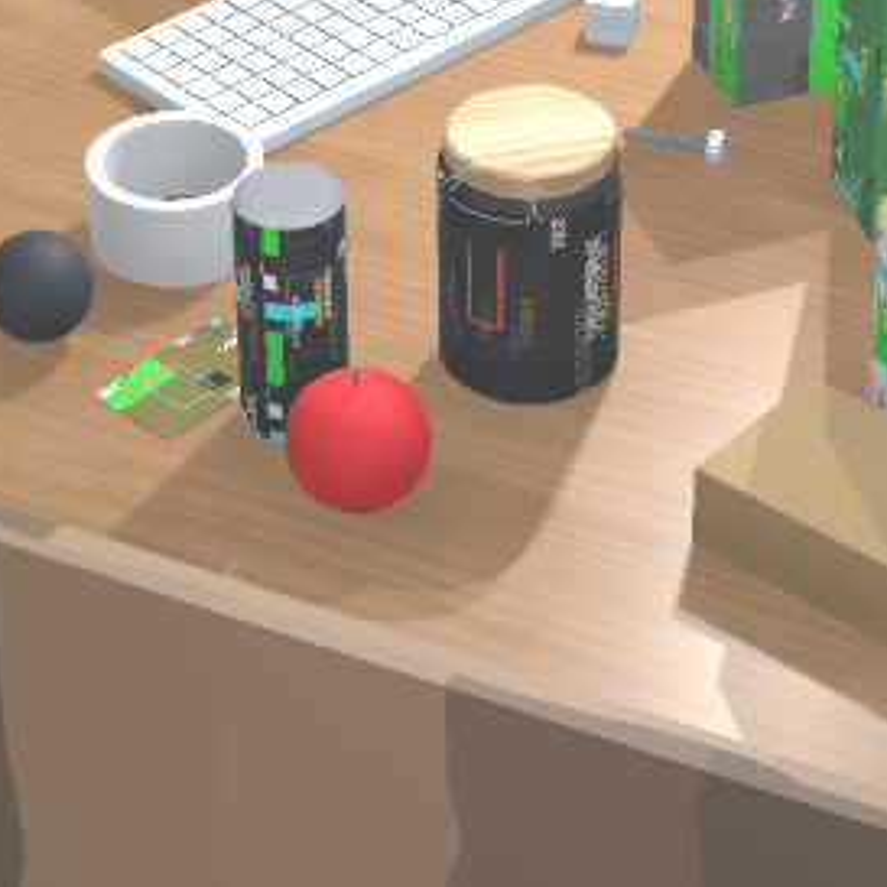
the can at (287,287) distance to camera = 1.7 m
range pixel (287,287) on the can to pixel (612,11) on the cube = 0.41 m
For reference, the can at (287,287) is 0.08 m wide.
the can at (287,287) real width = 0.08 m
